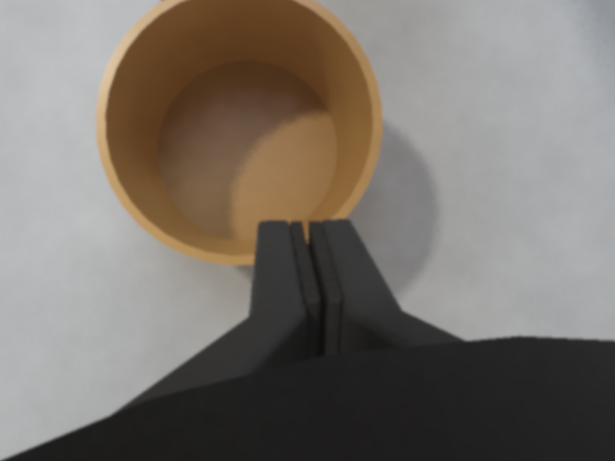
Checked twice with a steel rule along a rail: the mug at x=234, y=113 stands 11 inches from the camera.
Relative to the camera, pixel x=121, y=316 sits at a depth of 11.1 inches.
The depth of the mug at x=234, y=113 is 11 inches.
